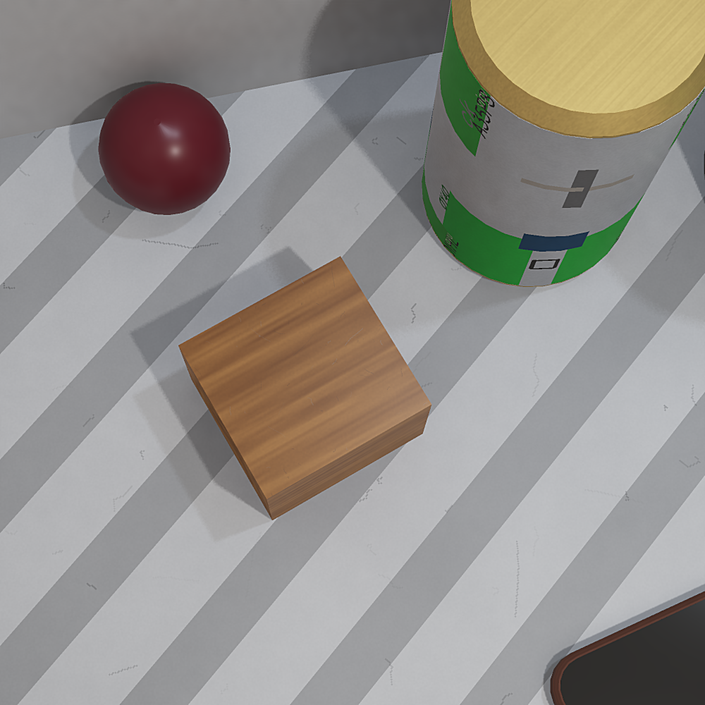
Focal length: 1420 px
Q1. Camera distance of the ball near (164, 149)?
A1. It's roughly 41.3 cm from the lens.

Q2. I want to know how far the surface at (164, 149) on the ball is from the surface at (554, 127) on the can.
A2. Around 13.2 cm, point to point.

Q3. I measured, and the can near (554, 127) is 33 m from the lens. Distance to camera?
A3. It looks closer to 33 cm, so I'd double-check that 33 m.

